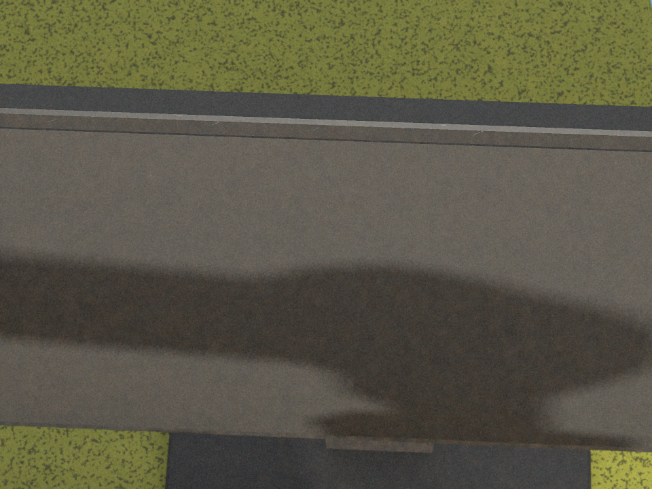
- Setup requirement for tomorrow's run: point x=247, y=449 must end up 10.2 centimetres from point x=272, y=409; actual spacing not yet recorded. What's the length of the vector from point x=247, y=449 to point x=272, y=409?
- The straight-line distance between point x=247, y=449 and point x=272, y=409 is 12.7 centimetres.
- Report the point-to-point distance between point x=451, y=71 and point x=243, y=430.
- Going straight from point x=451, y=71 to point x=243, y=430 covers 27.1 centimetres.
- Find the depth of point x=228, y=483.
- Along the camera's viewing axis, point x=228, y=483 is 74.9 centimetres out.
